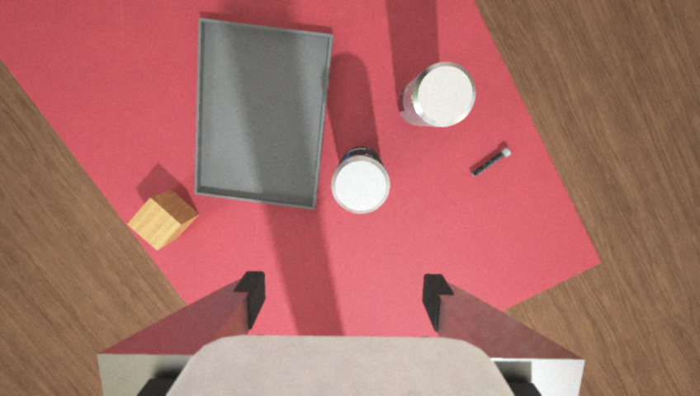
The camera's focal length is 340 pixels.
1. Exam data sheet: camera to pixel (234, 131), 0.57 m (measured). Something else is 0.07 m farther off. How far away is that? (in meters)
0.64 m
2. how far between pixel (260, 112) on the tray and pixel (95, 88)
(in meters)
0.278 m
